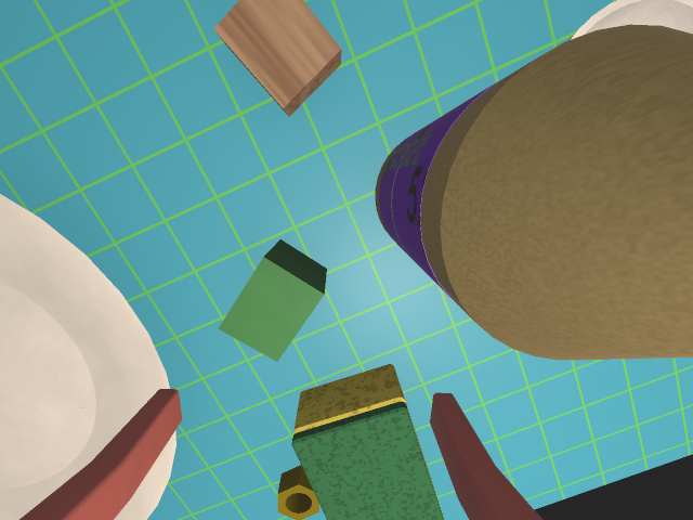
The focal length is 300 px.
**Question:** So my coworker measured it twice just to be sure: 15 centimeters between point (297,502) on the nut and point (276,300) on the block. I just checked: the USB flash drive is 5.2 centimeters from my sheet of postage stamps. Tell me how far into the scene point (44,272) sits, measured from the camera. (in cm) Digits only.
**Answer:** 14.2

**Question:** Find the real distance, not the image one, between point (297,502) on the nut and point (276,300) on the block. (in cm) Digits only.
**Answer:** 15

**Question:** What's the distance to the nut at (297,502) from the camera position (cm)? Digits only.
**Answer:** 18.9

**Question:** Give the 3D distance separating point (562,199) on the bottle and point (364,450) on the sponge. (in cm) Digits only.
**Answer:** 14.3

